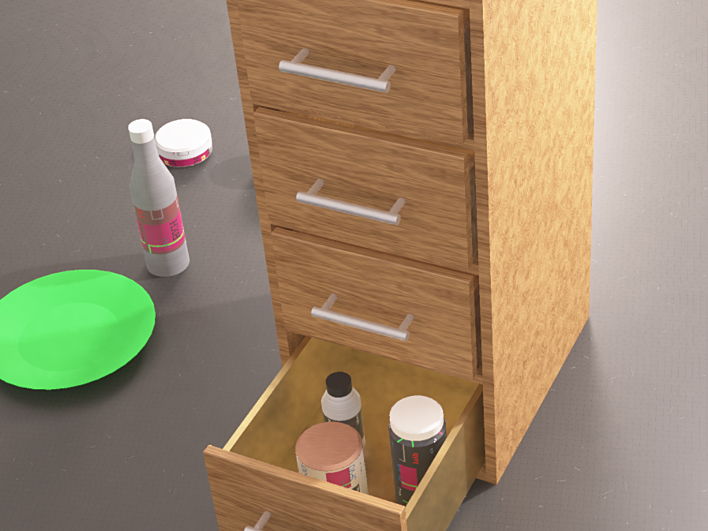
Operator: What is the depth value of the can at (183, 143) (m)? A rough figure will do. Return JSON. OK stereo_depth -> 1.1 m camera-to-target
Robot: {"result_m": 1.1}
